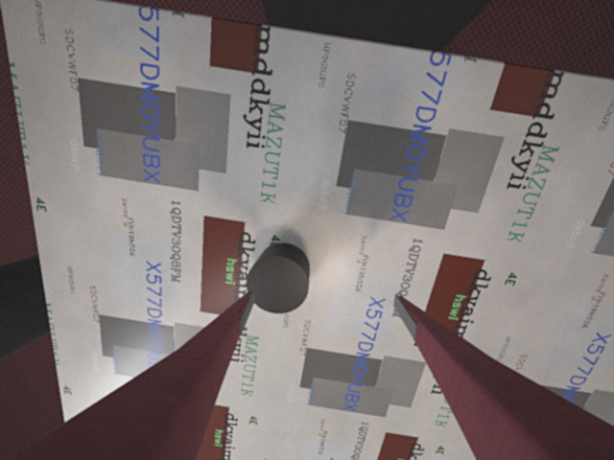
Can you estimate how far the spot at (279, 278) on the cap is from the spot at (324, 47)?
14.7 cm.
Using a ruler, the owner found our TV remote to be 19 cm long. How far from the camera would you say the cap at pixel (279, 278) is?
14.2 cm.
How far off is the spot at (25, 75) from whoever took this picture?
14.6 cm.
